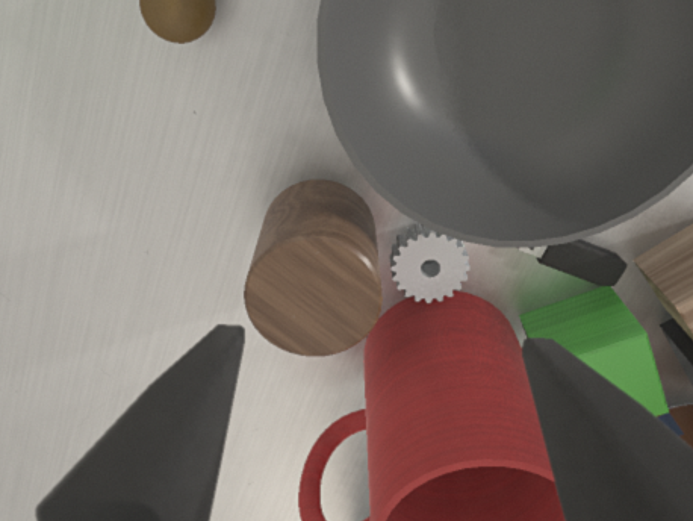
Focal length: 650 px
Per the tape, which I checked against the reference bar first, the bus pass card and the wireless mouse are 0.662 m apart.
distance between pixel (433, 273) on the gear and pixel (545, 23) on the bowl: 0.118 m
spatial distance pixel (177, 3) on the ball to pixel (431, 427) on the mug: 0.181 m
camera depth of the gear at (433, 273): 0.305 m
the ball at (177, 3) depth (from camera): 0.234 m
